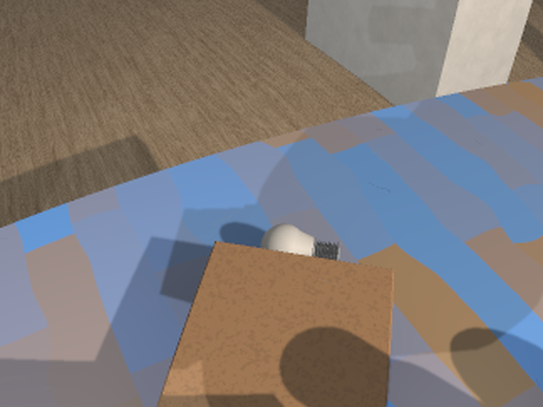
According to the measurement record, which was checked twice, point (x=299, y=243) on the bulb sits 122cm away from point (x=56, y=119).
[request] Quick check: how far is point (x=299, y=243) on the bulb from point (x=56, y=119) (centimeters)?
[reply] 122 cm.
